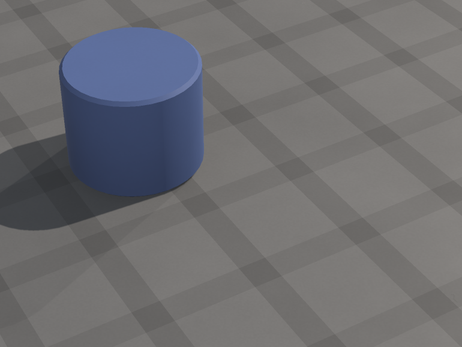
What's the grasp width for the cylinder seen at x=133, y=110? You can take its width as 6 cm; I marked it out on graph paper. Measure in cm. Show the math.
Physical span ≈ 6.0 cm (given)
There's nothing to calculate: the width is 6.0 cm.
